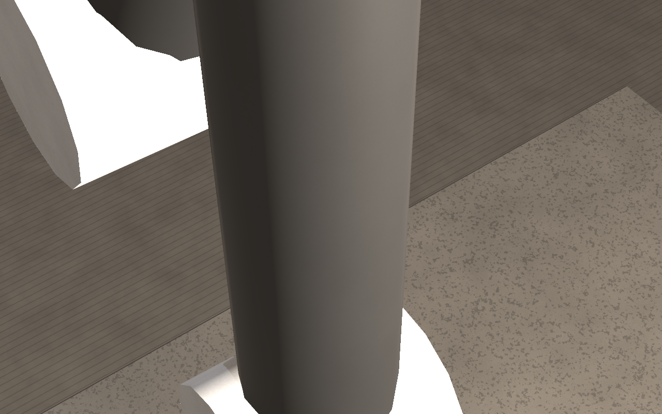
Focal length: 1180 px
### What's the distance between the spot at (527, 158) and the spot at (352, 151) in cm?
About 53.5 cm.

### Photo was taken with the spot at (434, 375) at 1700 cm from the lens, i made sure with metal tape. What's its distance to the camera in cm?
That 1700 cm doesn't fit this picture. I'd estimate 48.2 cm.

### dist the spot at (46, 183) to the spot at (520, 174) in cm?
About 128.4 cm.

